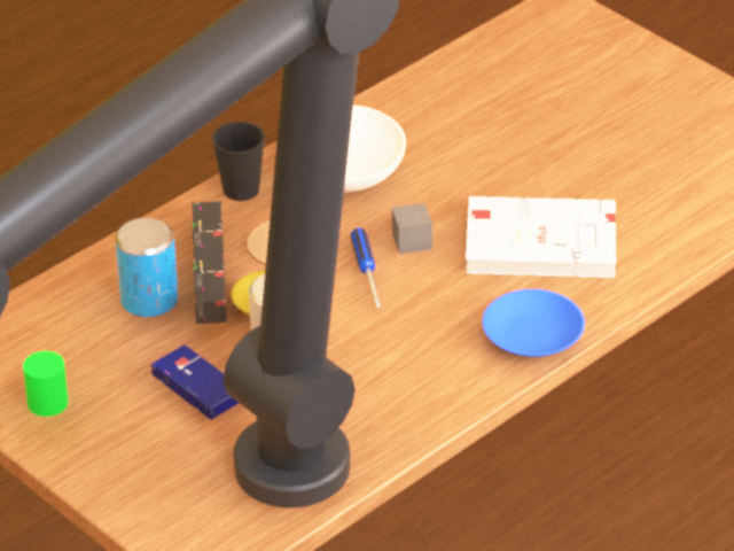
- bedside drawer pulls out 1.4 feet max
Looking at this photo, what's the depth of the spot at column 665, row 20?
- 19.2 feet
